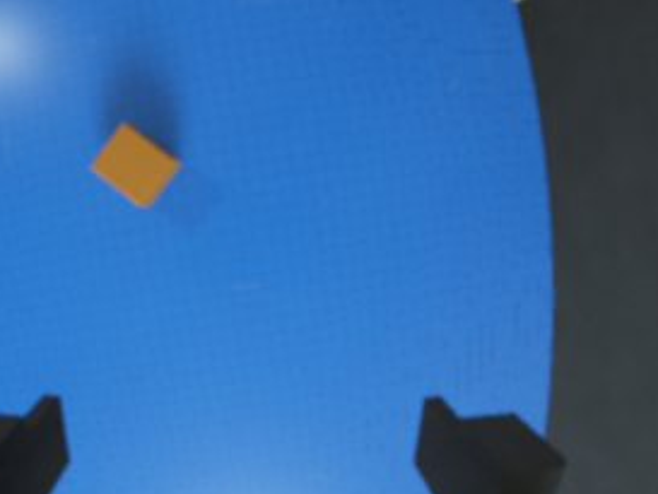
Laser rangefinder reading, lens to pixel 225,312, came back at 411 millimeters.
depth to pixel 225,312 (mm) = 411
